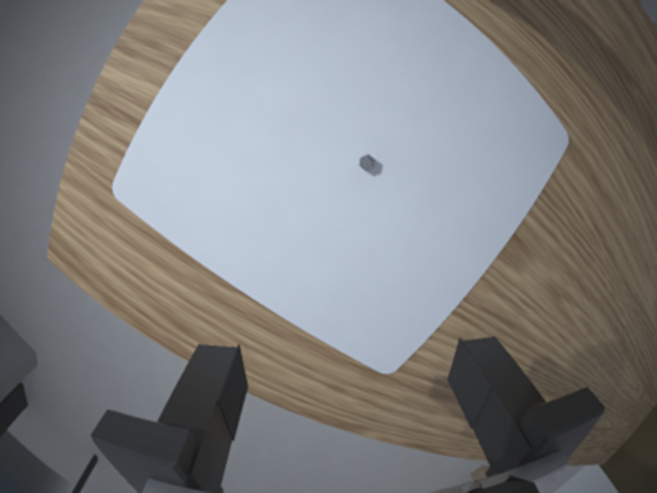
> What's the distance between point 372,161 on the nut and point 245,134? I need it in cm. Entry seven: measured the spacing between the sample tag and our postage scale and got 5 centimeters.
8.3 centimeters
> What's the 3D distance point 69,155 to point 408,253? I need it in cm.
28.6 centimeters
